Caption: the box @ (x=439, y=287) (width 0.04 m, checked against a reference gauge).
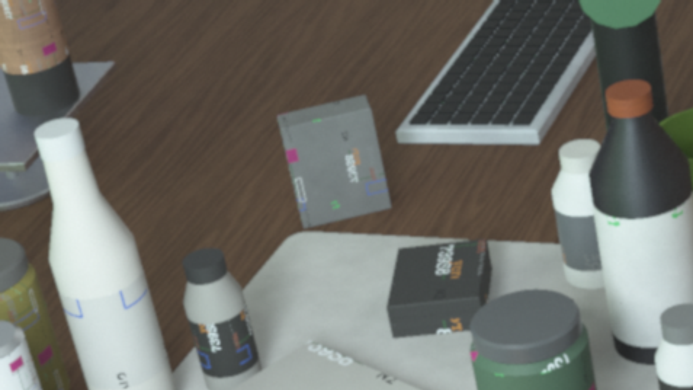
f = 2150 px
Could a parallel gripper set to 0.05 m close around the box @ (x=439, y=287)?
yep
